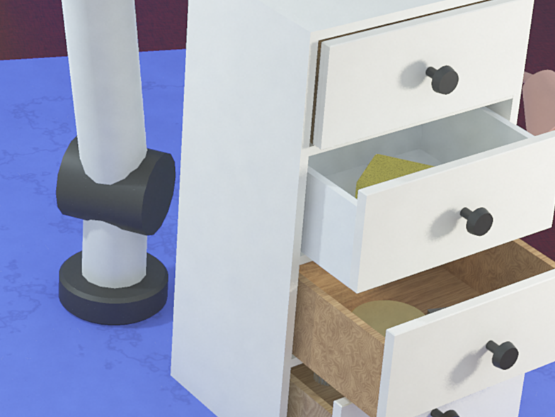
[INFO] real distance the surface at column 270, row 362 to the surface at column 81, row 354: 0.28 m
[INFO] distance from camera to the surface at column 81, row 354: 2.09 m
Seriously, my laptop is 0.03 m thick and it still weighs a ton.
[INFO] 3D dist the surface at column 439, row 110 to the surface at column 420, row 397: 0.27 m
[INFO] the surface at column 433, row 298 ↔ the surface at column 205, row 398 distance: 0.26 m
